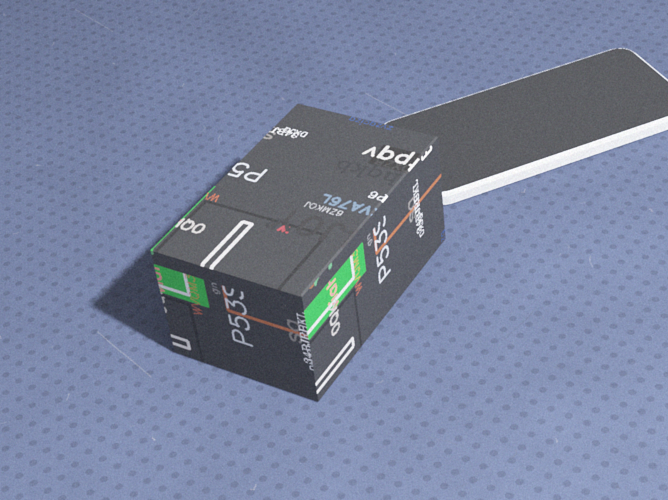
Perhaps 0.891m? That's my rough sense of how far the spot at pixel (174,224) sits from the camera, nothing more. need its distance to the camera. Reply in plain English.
0.714m from the camera.
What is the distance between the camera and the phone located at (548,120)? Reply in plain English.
Approximately 0.735m.
